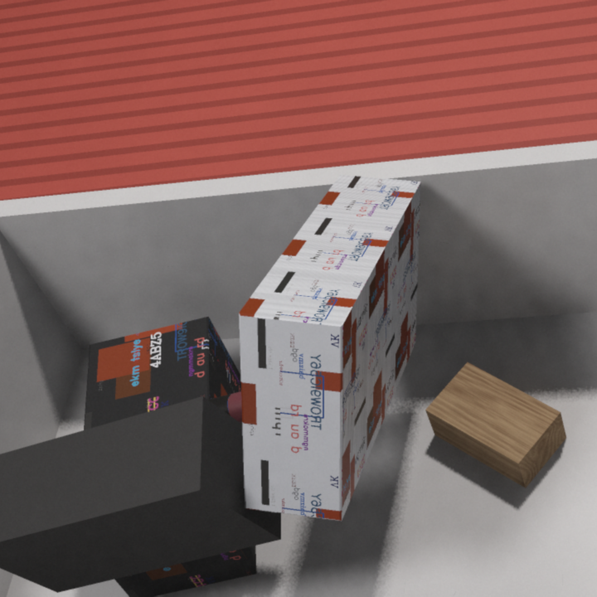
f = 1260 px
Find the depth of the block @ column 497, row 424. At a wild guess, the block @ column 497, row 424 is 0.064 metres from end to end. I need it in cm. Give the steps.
Physical size ≈ 6.5 cm
Edge pixels: (442, 391), (551, 455)
Size in the image = sqrt((551 - 442)^2 + (455 - 391)^2) = 126 px
Distance = focal length * physical size / size in the image = 1260 * 6.5 / 126 = 65.0 cm
